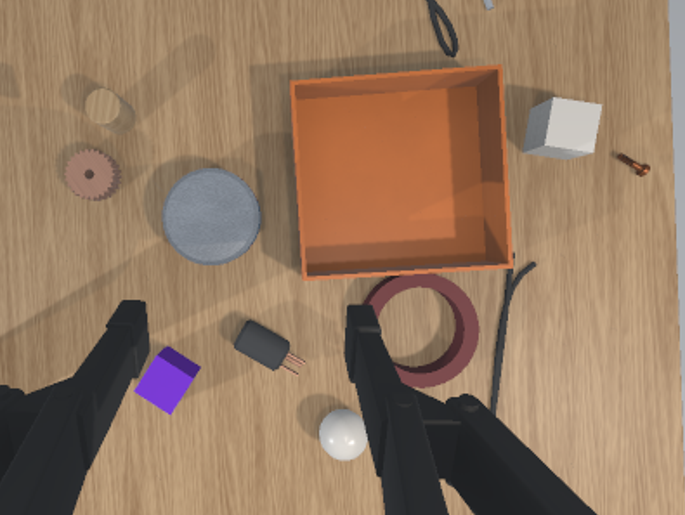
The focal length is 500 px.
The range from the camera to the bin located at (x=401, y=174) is 46.9 centimeters.
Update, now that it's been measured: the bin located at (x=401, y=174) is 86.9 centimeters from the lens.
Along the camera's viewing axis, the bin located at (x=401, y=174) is 86.9 centimeters out.
